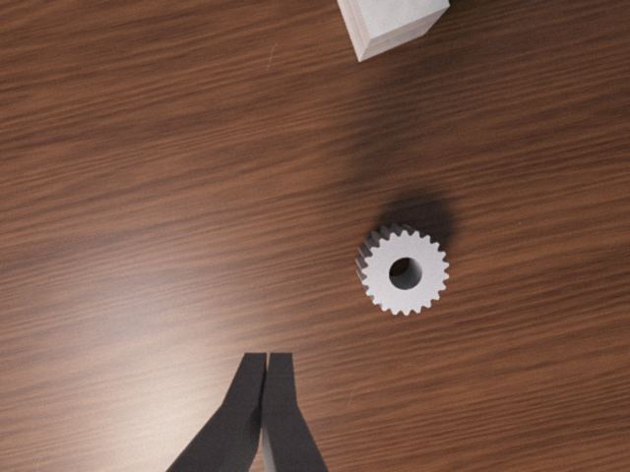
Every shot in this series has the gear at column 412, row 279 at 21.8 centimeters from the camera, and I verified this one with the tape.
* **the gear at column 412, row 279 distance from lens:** 21.8 centimeters.
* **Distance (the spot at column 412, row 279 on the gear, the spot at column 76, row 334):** 21.1 centimeters.
